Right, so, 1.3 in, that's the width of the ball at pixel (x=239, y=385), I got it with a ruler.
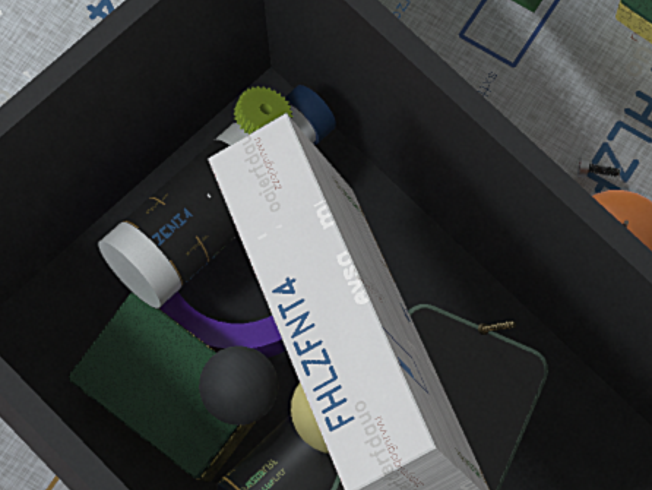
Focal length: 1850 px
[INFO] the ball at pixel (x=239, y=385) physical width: 1.3 in
